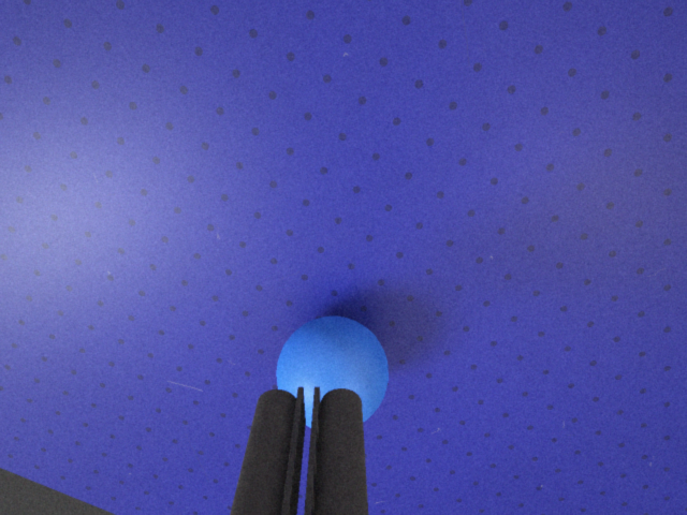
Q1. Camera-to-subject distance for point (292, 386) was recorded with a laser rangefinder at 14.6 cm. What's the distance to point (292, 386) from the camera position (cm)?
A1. 14.6 centimeters

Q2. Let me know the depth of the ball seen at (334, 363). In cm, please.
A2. 14.3 centimeters

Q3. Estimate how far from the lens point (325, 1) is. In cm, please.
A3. 13.5 centimeters

